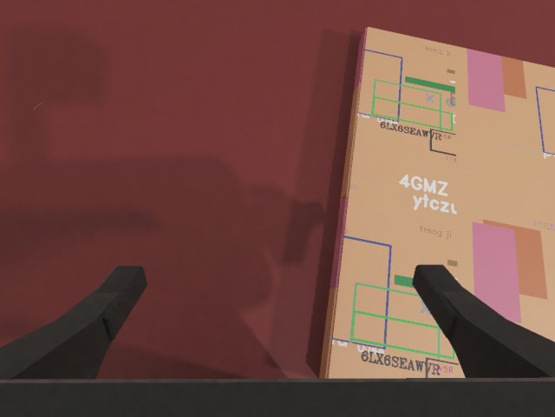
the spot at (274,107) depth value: 7 inches
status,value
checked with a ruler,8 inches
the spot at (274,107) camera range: 8 inches
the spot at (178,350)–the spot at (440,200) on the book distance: 7 inches
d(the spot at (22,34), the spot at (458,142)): 12 inches
